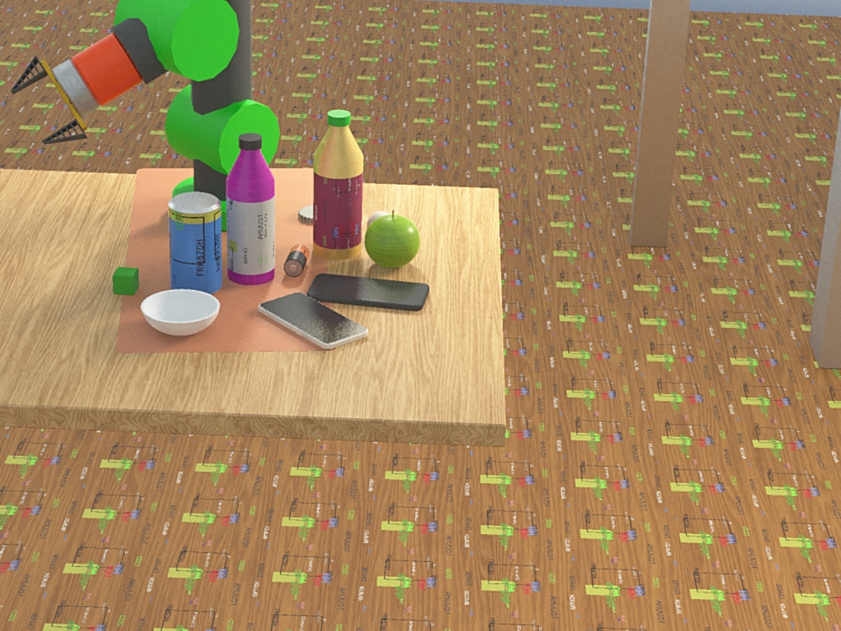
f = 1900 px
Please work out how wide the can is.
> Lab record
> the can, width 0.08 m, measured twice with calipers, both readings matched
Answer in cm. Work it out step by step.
Physical size = 8.0 cm (from the question)
There's nothing to calculate: the width is 8.0 cm.
